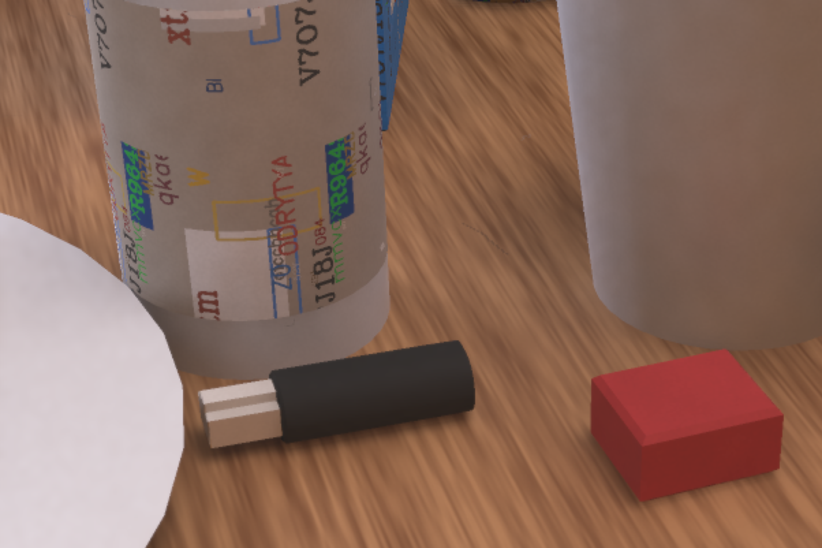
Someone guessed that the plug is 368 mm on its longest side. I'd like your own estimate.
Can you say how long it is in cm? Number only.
5.6
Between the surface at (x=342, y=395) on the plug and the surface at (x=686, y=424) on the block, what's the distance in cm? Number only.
7.1
